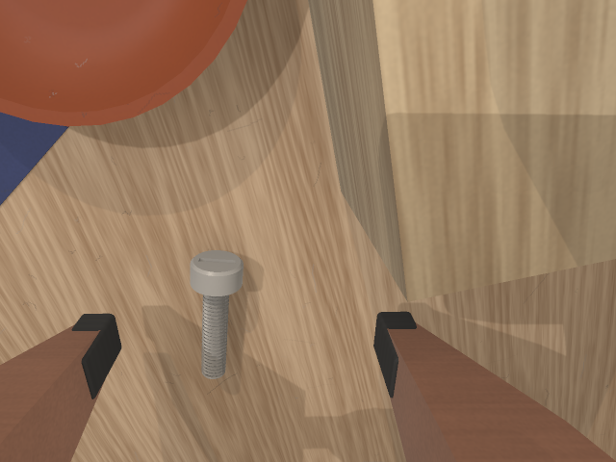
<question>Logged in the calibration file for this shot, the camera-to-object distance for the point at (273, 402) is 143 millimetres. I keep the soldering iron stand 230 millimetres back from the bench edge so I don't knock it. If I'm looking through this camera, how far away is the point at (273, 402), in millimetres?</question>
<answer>143</answer>
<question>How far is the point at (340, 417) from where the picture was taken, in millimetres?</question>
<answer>149</answer>
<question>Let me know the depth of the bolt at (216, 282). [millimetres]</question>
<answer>104</answer>
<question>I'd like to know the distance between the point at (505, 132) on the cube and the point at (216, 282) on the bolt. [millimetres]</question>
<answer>77</answer>
